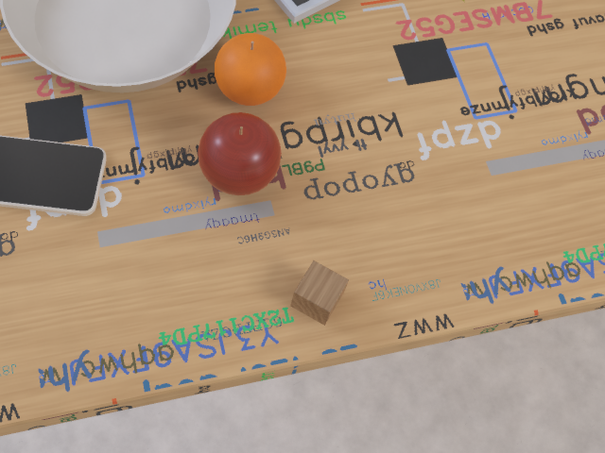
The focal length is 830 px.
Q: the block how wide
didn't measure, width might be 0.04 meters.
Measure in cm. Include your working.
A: Depth ≈ 72.1 cm
Edges: (300, 282), (337, 302)
Size in pixels = √((337 - 300)² + (302 - 282)²) = 42 px
True size = depth · size in pixels / focal length = 72.1 · 42 / 830 = 3.6 cm
